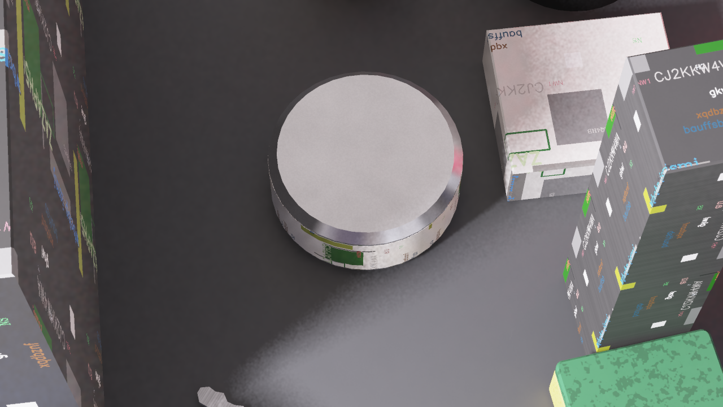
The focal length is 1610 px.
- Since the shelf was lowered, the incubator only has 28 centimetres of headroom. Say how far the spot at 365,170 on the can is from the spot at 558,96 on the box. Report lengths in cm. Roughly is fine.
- approx. 10 centimetres
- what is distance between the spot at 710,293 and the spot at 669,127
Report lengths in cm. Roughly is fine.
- approx. 20 centimetres
